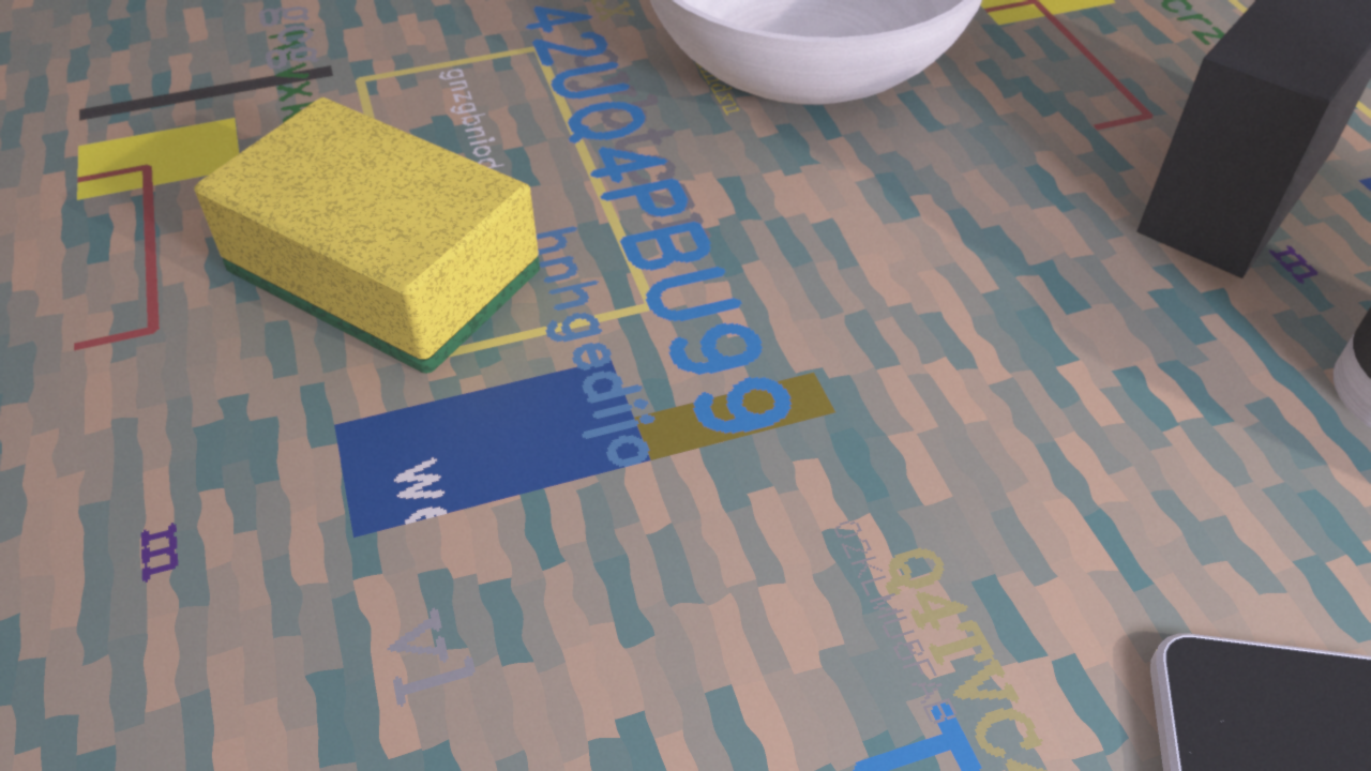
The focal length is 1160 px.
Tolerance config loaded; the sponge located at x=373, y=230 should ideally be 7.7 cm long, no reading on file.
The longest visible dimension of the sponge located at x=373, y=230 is 10.3 cm.
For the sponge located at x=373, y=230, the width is 7 cm.
